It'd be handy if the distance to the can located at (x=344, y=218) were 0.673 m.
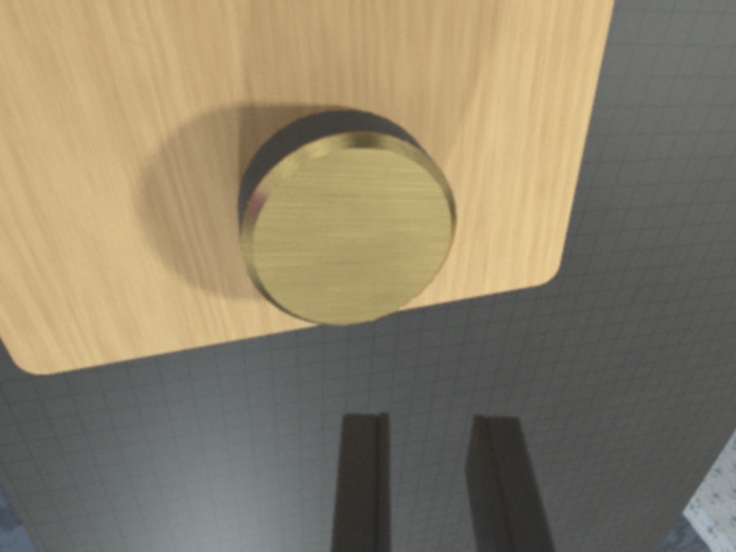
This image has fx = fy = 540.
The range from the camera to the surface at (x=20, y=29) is 0.174 m.
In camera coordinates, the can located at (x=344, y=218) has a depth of 0.199 m.
